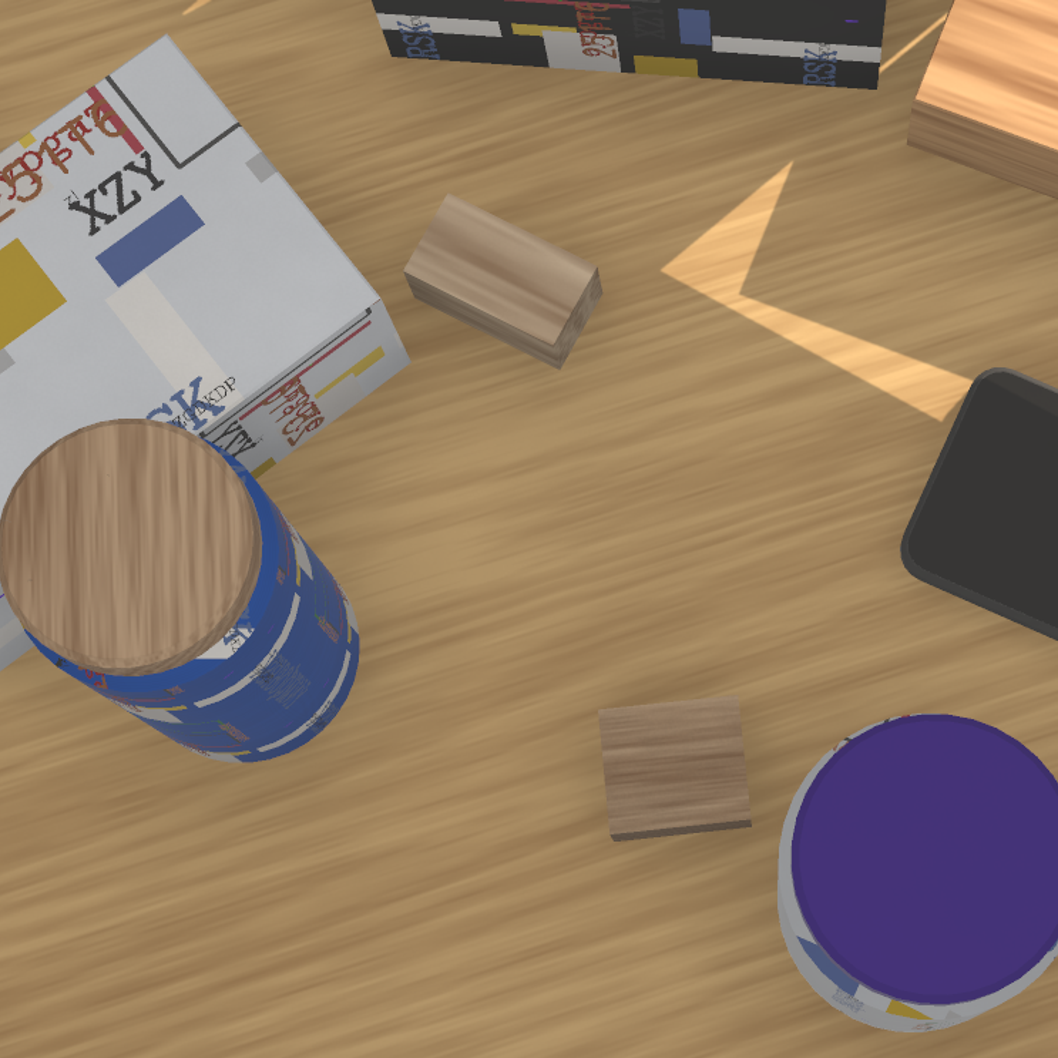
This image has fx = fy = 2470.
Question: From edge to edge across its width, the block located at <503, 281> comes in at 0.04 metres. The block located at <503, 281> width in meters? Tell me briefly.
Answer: 0.04 metres

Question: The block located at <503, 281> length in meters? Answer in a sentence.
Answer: It's 0.07 metres long.

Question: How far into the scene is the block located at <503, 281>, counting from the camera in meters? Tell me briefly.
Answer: 0.91 metres.

